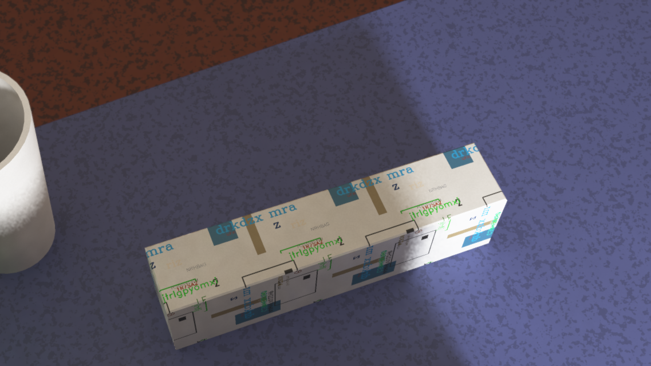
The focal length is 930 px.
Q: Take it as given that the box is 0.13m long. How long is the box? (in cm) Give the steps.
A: Physical size = 13.0 cm (given)
So the length is 13.0 cm.
